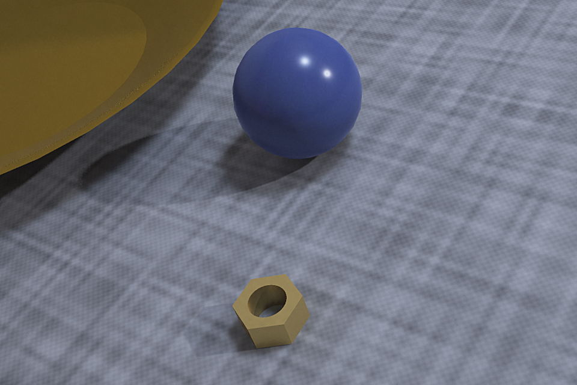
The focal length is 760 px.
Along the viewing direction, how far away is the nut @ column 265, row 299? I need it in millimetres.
approximately 198 mm
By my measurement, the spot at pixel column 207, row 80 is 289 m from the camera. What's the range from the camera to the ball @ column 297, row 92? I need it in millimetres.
approximately 213 mm
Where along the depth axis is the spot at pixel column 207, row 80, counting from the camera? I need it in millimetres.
Roughly 289 mm. The 289 m figure must have the wrong number or unit.
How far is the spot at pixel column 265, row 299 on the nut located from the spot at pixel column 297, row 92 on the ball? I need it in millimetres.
approximately 58 mm
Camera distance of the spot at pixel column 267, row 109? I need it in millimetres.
approximately 216 mm
